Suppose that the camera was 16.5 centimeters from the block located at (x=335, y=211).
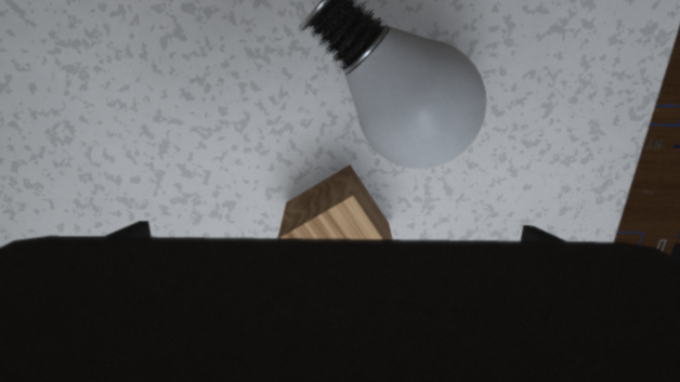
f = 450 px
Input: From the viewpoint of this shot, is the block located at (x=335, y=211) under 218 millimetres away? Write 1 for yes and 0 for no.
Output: 1
